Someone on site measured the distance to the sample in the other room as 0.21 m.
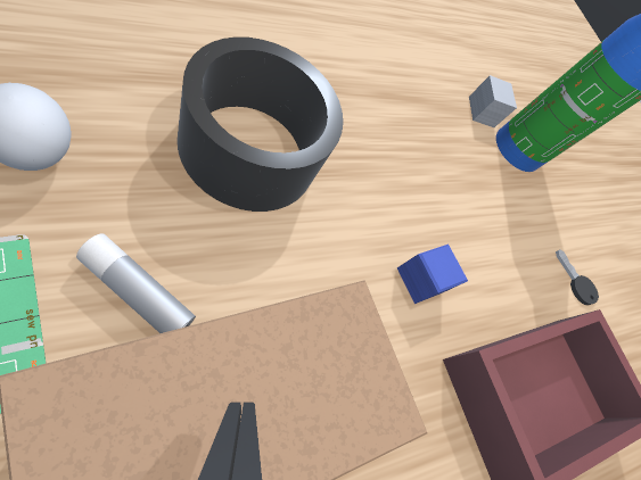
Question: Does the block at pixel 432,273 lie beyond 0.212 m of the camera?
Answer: Yes.

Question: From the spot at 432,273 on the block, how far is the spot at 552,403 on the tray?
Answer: 0.13 m.

